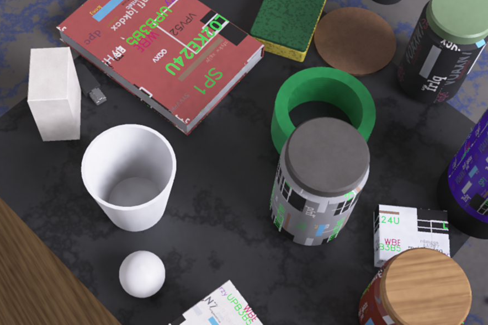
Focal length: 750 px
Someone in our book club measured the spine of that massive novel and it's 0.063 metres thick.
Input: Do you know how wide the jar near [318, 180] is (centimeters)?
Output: 7.4
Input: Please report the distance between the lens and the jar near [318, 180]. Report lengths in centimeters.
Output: 62.1
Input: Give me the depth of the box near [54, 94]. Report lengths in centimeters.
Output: 71.3
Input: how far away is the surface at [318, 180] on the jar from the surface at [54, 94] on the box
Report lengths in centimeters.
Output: 26.6
